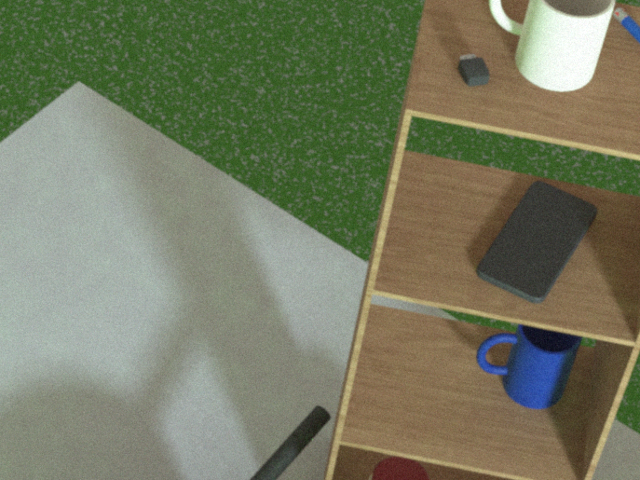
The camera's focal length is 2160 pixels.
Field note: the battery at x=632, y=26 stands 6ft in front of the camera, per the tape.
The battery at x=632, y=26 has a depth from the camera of 6ft.
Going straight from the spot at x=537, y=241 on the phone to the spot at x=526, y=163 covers 5.3ft.
